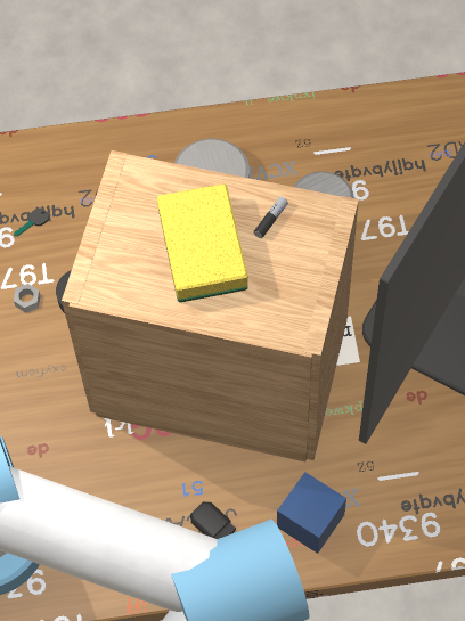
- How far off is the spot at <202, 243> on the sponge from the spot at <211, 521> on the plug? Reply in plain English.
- From the spot at <211, 521> on the plug to the spot at <202, 243> on the sponge it is 0.32 metres.
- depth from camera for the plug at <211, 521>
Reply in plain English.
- Seen from the camera, the plug at <211, 521> lies at a depth of 1.58 metres.
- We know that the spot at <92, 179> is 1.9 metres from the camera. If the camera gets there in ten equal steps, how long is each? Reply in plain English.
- That comes to 0.19 metres.
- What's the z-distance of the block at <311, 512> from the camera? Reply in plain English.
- The camera is separated from the block at <311, 512> by 1.65 metres.
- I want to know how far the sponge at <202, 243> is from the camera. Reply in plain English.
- The sponge at <202, 243> has a depth from the camera of 1.51 metres.
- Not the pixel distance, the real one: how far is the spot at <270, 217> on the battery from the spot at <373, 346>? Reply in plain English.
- The segment joining the spot at <270, 217> on the battery and the spot at <373, 346> has a length of 0.22 metres.
